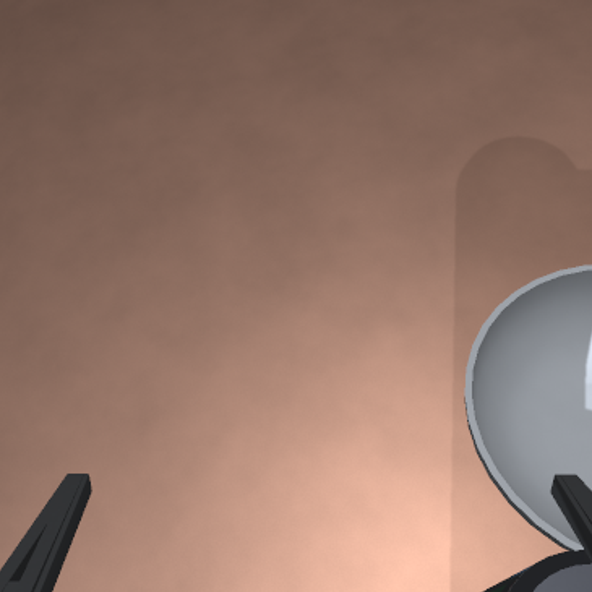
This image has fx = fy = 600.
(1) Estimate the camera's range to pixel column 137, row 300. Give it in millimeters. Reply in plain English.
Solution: The depth is 382 millimeters.
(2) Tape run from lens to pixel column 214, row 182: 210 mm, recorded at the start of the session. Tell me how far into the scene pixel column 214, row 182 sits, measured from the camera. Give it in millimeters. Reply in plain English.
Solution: From what you told me, 210 millimeters.
